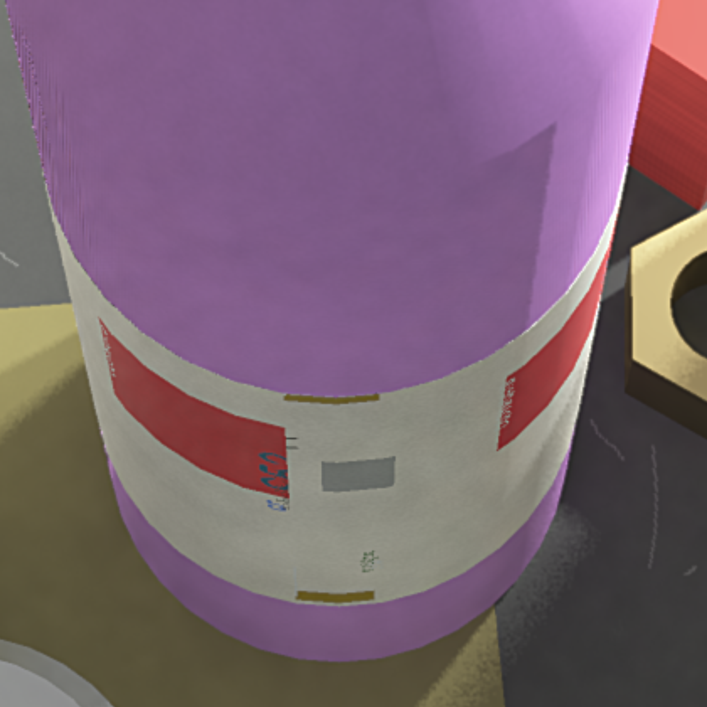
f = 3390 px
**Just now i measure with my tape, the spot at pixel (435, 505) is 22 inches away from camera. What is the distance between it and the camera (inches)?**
22 inches

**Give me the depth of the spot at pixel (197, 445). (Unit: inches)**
21.1 inches

